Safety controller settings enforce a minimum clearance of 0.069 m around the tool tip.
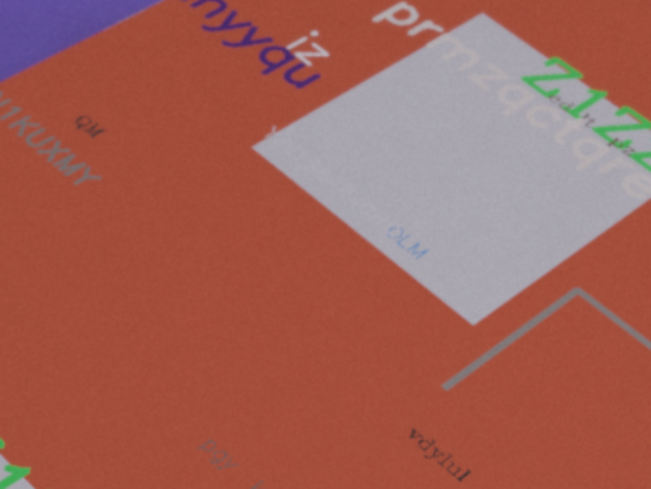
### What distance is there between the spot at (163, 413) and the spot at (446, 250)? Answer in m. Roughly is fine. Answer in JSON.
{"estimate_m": 0.06}

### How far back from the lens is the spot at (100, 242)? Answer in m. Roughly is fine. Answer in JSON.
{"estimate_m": 0.28}

